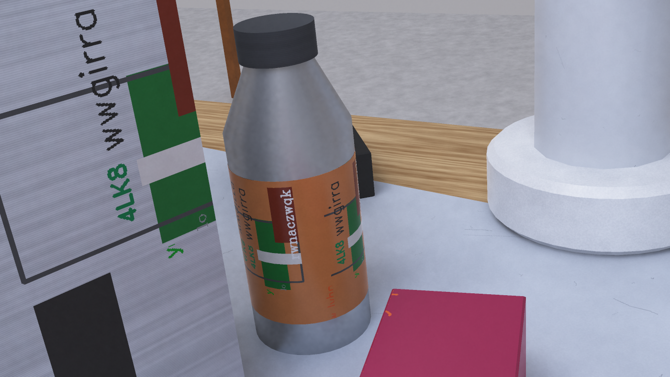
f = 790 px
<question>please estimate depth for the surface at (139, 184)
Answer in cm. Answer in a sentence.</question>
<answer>The distance from the camera to the surface at (139, 184) is 23.5cm.</answer>
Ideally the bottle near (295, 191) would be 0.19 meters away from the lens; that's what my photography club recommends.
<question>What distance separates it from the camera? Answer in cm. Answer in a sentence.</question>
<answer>In camera coordinates, the bottle near (295, 191) has a depth of 29.1cm.</answer>
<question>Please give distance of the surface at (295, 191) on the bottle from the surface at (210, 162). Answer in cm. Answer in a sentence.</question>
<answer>Measured in 3D, the distance from the surface at (295, 191) on the bottle to the surface at (210, 162) is 24.5cm.</answer>
